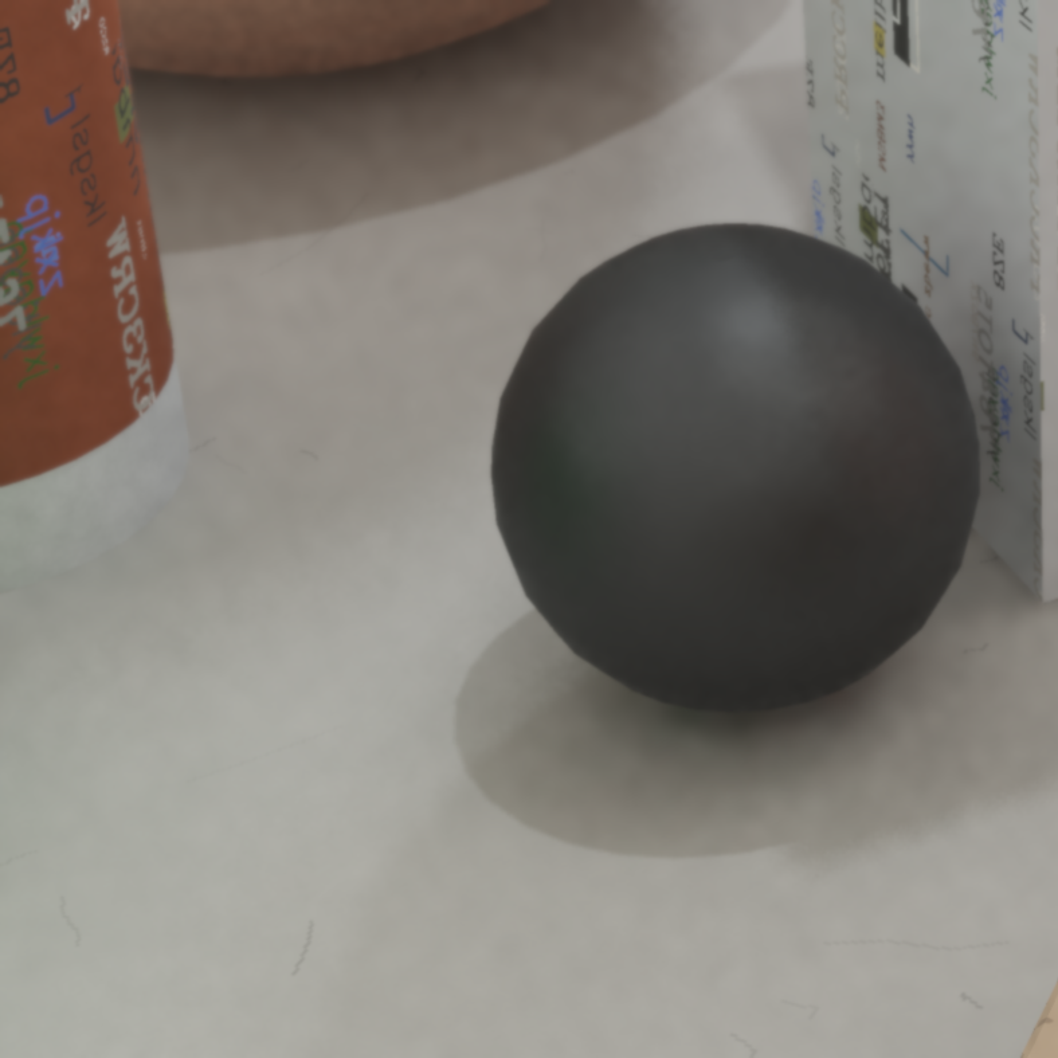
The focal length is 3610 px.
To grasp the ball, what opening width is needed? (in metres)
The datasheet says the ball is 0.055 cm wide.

Roughly 0.055 m. The 0.055 cm figure must have the wrong number or unit.

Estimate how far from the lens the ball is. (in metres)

0.392 m

